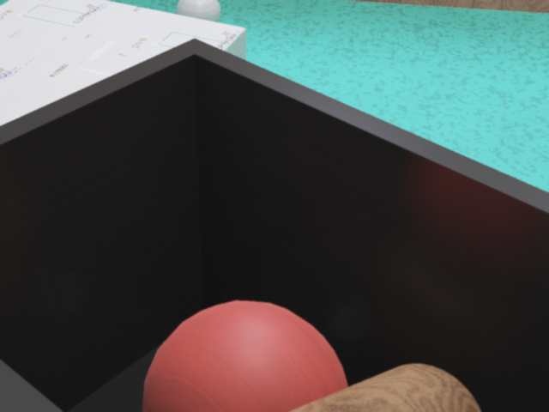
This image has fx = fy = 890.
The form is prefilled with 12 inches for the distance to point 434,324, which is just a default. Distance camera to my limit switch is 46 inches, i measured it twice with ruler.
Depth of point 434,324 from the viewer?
15.3 inches
